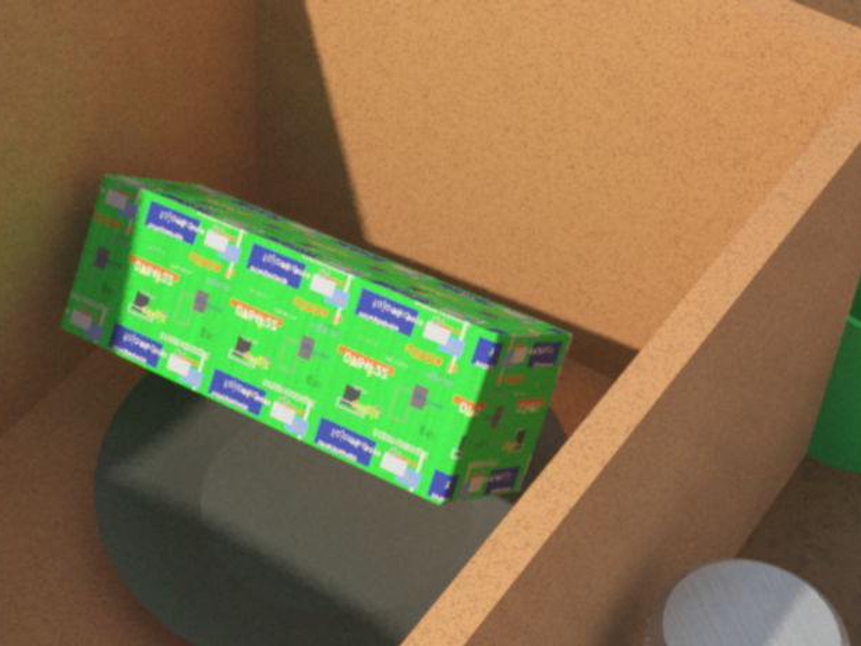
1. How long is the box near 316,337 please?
200 mm.
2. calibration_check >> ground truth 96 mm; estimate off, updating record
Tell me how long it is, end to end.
96 mm.
